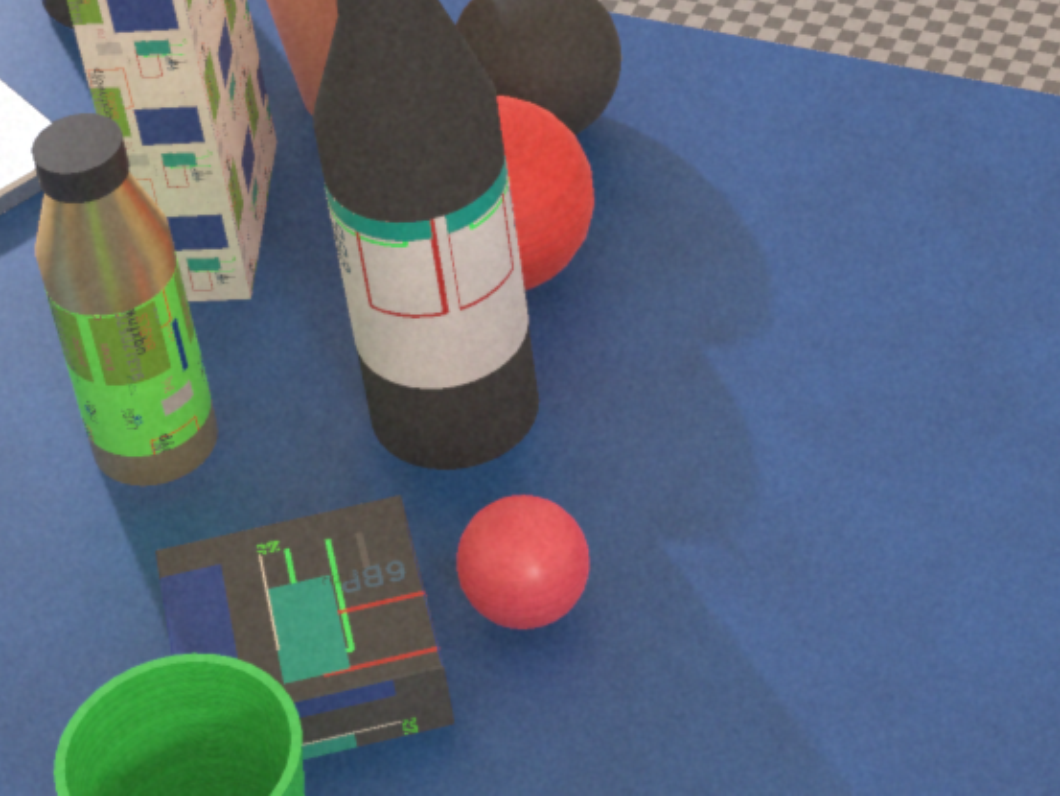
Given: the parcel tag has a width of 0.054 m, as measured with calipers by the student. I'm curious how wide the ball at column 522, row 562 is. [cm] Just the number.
4.2
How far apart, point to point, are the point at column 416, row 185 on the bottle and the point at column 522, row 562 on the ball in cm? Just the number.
12.4
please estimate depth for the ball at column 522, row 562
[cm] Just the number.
90.4
